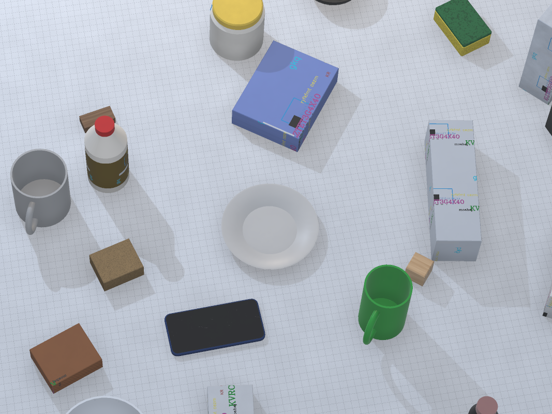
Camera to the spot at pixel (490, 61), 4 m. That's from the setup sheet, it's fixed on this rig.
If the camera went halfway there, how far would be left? 2 m
